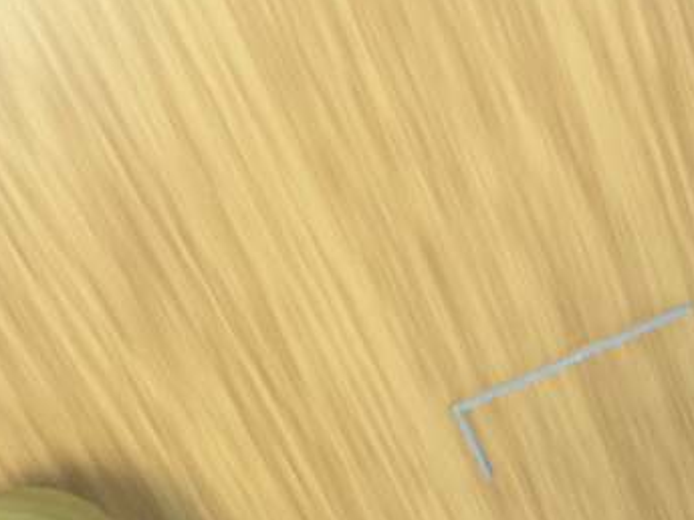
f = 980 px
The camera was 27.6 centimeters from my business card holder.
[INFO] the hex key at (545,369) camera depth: 26.4 centimeters.
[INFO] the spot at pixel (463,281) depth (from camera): 25.9 centimeters.
